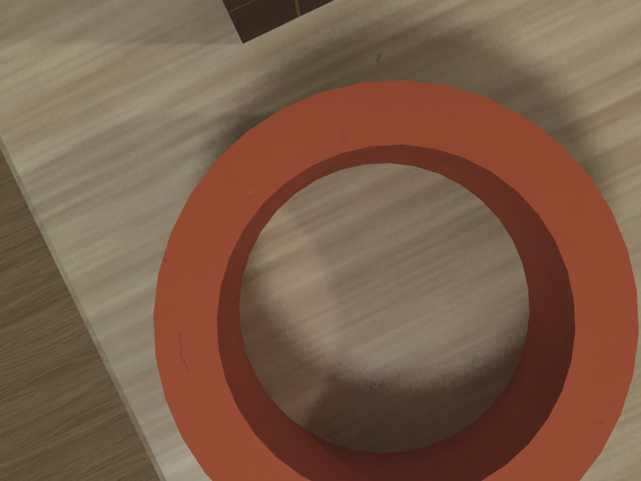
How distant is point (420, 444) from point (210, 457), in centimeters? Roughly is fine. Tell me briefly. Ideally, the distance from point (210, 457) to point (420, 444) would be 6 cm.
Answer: Straight line: 7 cm.
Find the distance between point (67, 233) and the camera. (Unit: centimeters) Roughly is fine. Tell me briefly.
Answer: Around 25 cm.
